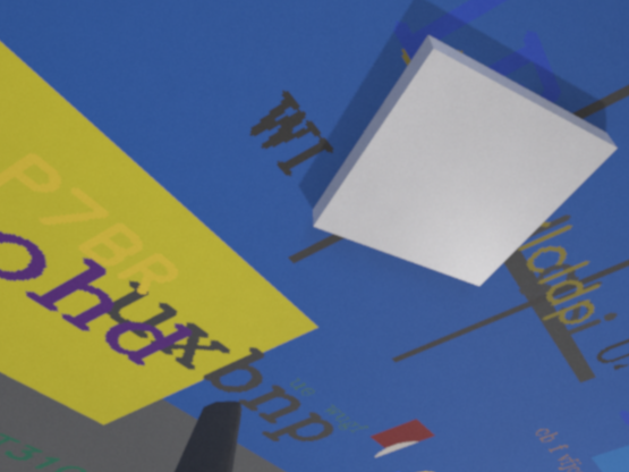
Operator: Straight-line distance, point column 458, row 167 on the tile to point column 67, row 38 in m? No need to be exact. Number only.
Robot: 0.1
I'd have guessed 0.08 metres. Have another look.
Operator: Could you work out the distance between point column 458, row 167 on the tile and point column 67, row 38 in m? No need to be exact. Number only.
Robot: 0.1
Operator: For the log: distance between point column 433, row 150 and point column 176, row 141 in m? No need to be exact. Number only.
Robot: 0.07
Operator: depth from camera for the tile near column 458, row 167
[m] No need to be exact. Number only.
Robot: 0.15
